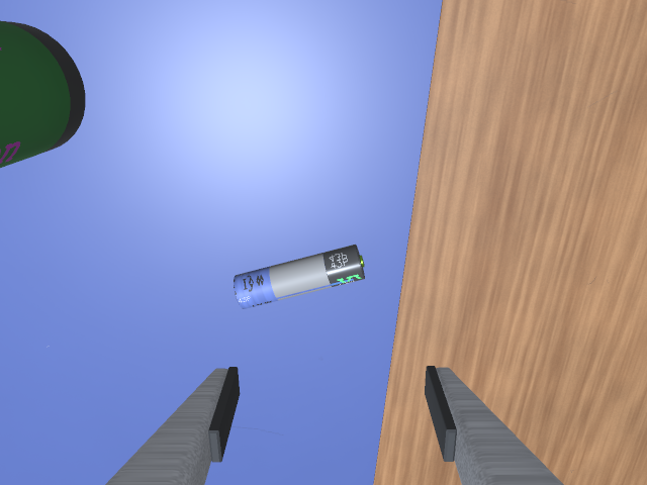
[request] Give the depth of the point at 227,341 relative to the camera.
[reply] 28.3 cm
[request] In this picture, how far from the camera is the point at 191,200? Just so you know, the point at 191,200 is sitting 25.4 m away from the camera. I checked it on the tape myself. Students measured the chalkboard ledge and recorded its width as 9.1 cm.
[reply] It looks closer to 25.4 cm, so I'd double-check that 25.4 m.
